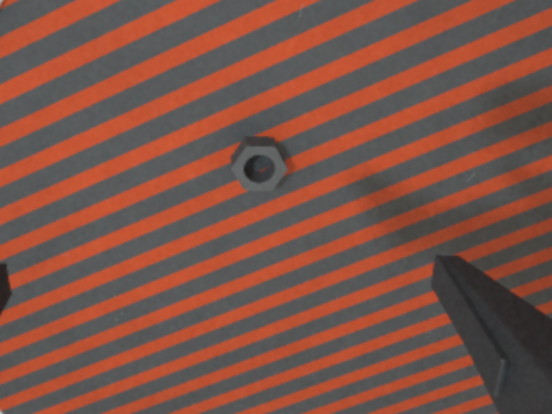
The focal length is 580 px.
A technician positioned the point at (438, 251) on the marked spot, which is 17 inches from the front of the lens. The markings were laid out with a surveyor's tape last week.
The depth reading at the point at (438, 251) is 17 inches.
